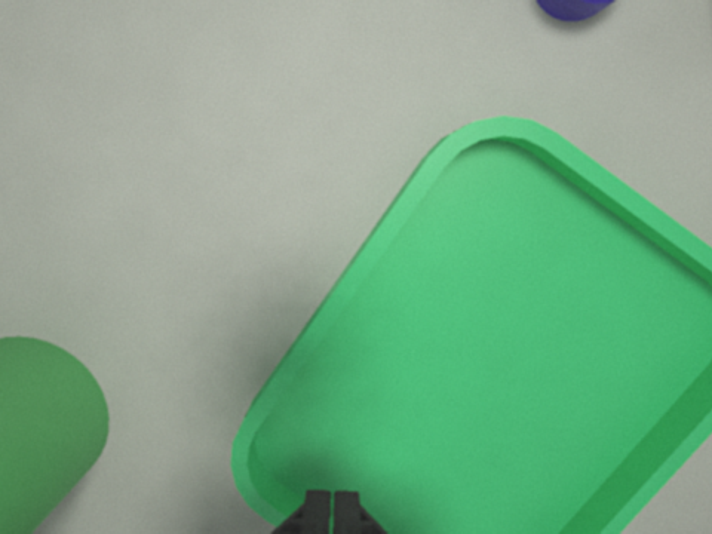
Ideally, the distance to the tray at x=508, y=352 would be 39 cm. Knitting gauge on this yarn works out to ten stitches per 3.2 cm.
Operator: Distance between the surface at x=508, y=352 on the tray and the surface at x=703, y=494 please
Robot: 13.4 cm
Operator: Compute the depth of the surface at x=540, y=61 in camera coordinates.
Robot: 22.4 cm
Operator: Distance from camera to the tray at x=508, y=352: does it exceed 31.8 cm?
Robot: no
